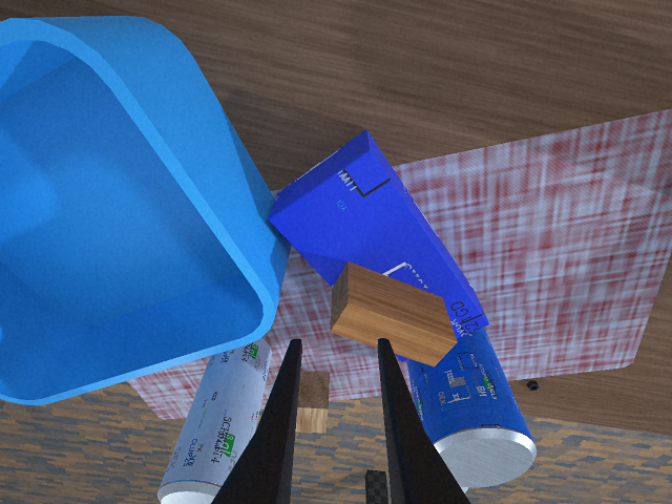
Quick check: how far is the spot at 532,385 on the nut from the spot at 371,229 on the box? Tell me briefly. Straight line: 26.7 centimetres.
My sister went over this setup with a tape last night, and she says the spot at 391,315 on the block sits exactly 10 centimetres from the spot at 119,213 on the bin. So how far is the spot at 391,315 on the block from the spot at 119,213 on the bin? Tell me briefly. It comes to 10 centimetres.
